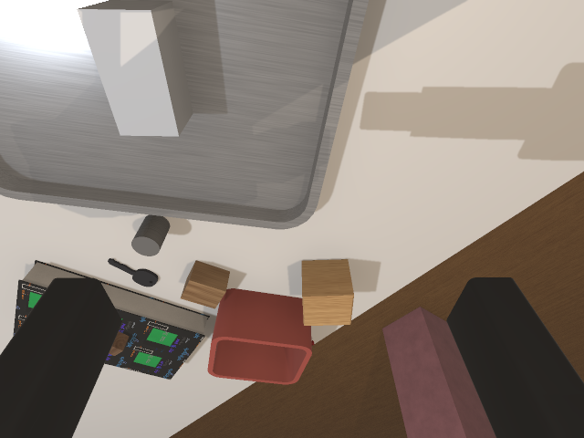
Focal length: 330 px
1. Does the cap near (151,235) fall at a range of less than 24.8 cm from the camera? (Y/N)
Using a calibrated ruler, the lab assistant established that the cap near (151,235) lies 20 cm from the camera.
Y
